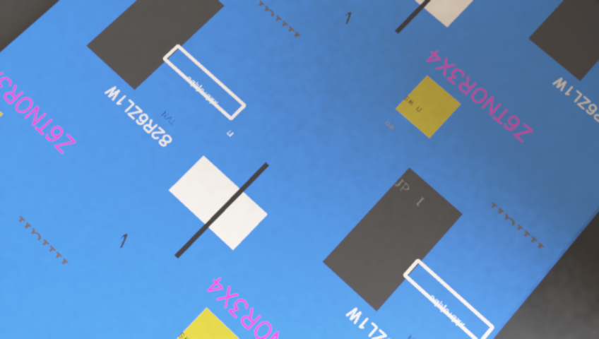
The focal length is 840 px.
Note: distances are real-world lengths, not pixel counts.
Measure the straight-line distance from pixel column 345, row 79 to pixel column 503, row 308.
78 mm
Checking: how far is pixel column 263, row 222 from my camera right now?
229 mm
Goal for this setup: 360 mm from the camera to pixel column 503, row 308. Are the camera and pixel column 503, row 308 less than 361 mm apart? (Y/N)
Y
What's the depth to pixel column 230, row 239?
228 mm
